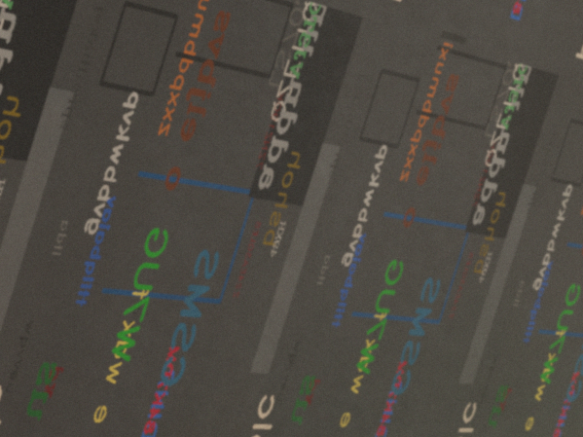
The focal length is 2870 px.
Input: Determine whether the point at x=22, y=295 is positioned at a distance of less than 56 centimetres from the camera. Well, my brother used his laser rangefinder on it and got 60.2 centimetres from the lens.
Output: No.
